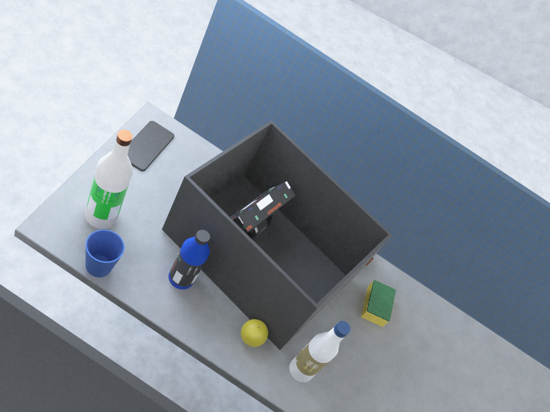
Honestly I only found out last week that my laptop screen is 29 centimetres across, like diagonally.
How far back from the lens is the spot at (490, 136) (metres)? 3.87 m.
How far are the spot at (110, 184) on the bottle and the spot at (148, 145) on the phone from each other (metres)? 0.33 m.
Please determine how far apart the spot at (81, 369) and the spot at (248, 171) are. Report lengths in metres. 0.71 m.
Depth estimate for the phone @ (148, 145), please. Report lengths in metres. 1.83 m.
